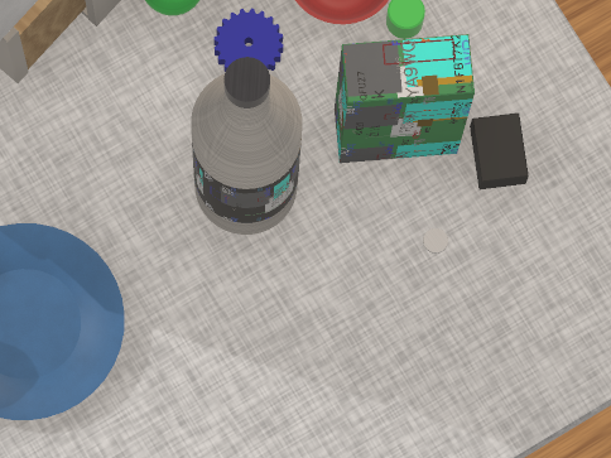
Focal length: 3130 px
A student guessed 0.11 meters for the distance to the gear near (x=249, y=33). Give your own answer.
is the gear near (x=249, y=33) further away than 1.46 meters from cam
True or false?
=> true
